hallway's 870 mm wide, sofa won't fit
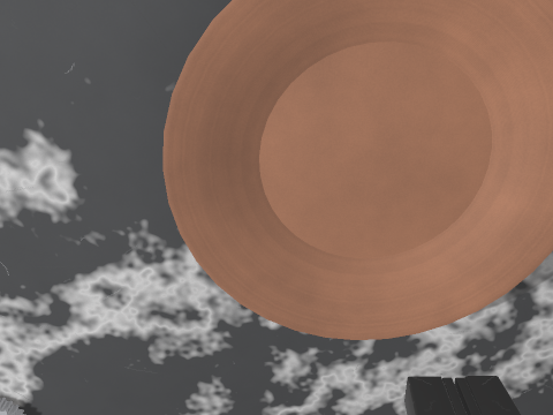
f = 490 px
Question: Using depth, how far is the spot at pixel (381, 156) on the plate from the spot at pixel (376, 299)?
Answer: Taking depth into account, the spot at pixel (381, 156) on the plate and the spot at pixel (376, 299) are 86 mm apart.

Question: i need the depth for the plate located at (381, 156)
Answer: The depth of the plate located at (381, 156) is 249 mm.

